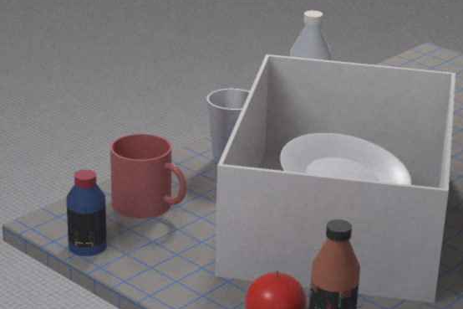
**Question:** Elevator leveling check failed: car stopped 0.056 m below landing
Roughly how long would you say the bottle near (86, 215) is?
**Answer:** about 0.12 m

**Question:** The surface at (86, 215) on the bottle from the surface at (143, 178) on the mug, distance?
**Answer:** about 0.13 m

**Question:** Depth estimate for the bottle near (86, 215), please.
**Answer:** about 1.66 m

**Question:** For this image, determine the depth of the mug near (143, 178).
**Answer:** about 1.76 m

